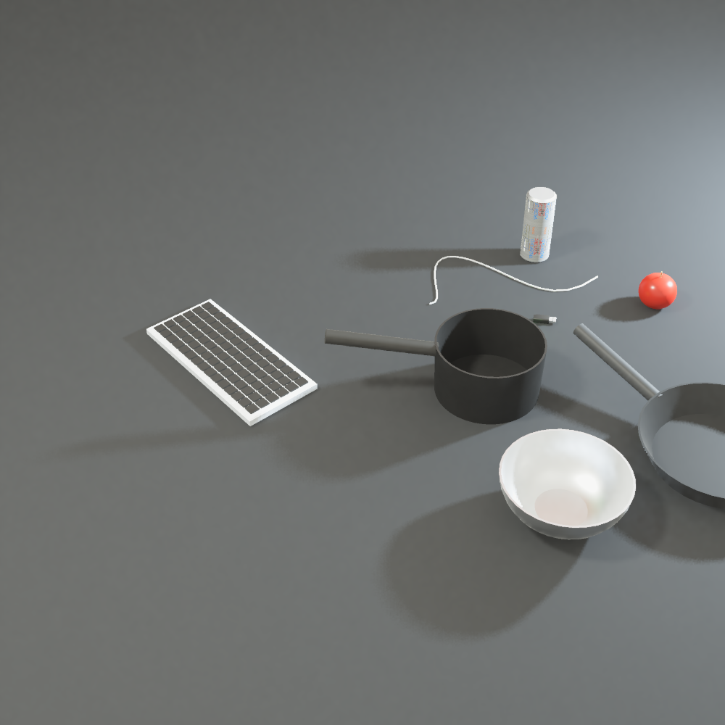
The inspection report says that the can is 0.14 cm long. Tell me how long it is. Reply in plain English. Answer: That 0.14 cm doesn't fit this picture. I'd estimate 0.14 m.
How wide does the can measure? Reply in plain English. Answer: Just about 0.05 m.
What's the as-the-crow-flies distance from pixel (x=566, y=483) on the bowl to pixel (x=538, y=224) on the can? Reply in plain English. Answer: About 0.56 m apart.
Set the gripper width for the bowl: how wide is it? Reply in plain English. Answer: The bowl: about 0.18 m.
